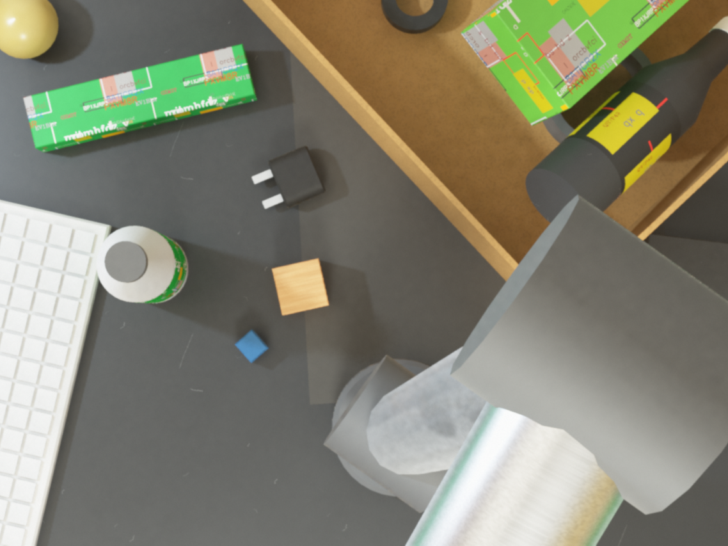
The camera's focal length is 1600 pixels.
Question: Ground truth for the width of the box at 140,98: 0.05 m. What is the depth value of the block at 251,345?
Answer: 1.4 m

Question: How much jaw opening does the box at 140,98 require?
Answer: 0.05 m

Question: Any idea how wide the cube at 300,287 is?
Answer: 0.04 m

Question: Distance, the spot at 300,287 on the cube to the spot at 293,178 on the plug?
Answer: 0.1 m

